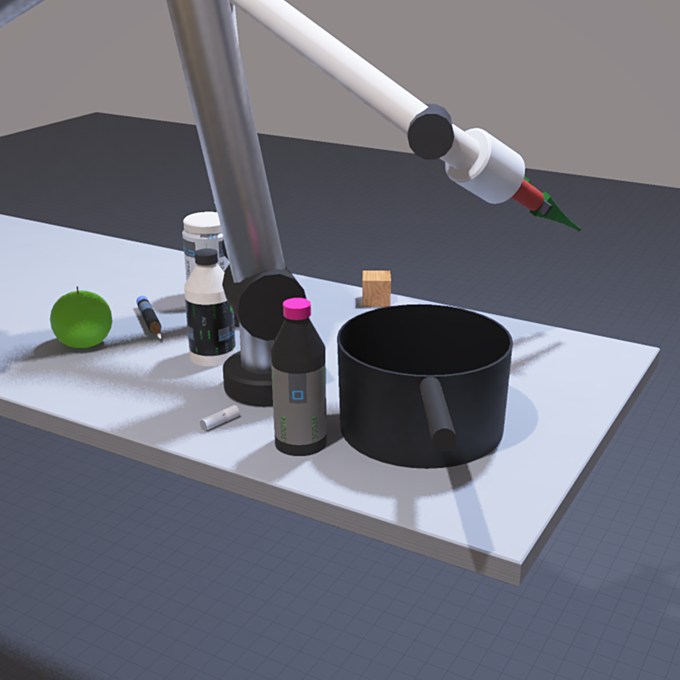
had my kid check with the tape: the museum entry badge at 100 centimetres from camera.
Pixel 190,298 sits 127.8 centimetres from the camera.
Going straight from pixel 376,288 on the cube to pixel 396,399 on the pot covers 46.5 centimetres.
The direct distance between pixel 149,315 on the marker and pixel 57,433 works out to 27.5 centimetres.
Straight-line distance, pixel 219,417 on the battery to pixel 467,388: 30.5 centimetres.
